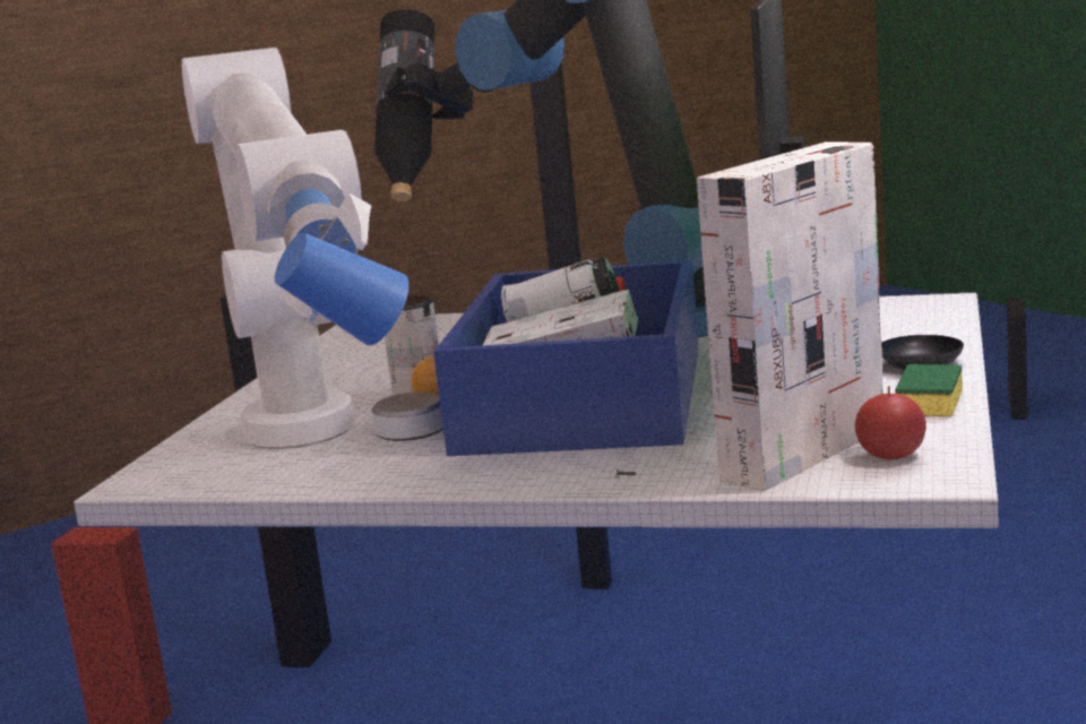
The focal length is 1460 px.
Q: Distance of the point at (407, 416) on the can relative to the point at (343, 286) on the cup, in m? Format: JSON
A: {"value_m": 0.41}
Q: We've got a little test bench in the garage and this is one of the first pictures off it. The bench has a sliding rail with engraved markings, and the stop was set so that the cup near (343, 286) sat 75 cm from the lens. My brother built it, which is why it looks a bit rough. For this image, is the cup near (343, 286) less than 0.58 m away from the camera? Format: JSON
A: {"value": false}
